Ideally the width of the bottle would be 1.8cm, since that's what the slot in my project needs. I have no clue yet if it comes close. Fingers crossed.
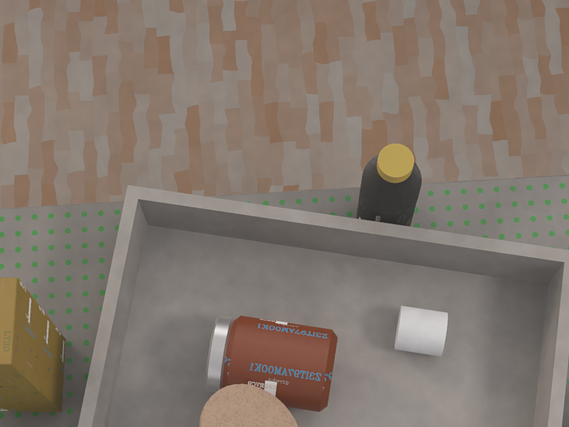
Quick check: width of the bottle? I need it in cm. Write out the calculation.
Distance from the camera ~ 104.8 cm
Endpoints: (362, 178), (420, 187)
Size in pixels = sqrt((420 - 362)**2 + (187 - 178)**2) = 59 px
Focal length ~ 1230 px
Actual size = distance from the camera * size in pixels / focal length = 104.8 * 59 / 1230 = 5.0 cm
